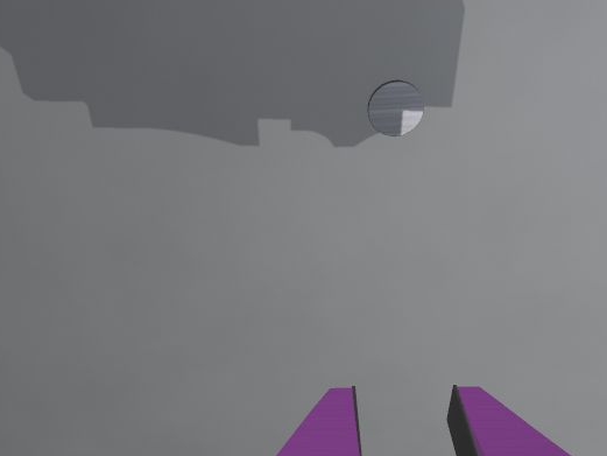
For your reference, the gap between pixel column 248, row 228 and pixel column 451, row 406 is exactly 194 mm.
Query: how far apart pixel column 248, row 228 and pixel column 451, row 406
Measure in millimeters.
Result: 194 mm
